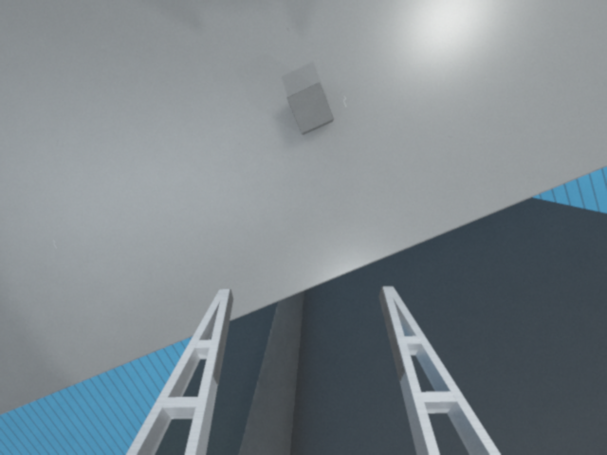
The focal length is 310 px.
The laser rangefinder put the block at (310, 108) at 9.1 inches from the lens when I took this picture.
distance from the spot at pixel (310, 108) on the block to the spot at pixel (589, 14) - 8.5 inches
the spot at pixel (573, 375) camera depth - 15.8 inches
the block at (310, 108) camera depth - 9.1 inches
